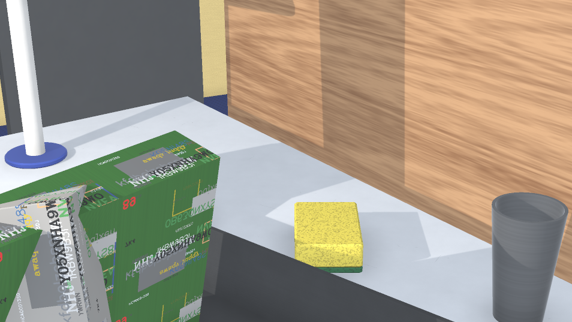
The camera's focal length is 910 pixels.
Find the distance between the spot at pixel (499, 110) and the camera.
105.6 cm
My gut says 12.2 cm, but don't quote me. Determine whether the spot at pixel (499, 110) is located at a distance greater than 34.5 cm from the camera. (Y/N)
Y
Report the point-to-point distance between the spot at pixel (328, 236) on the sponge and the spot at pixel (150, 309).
24.1 cm
